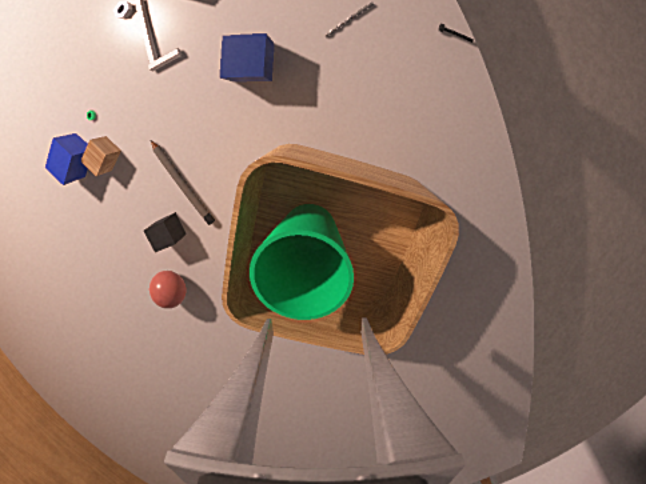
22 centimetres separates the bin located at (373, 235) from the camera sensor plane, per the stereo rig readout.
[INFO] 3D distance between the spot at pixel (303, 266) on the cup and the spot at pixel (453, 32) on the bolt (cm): 19.5
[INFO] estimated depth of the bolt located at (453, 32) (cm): 15.6
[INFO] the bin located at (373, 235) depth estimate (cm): 22
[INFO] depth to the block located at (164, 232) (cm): 20.3
